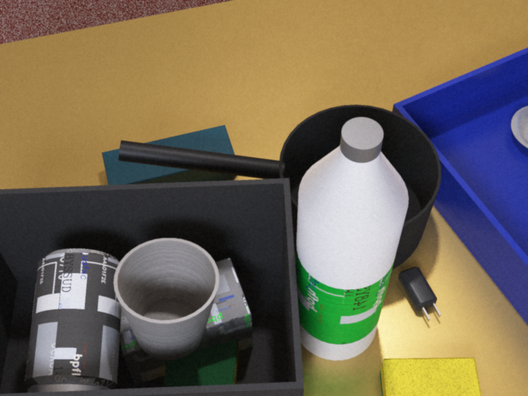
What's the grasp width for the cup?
85 millimetres
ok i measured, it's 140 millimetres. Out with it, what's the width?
140 millimetres
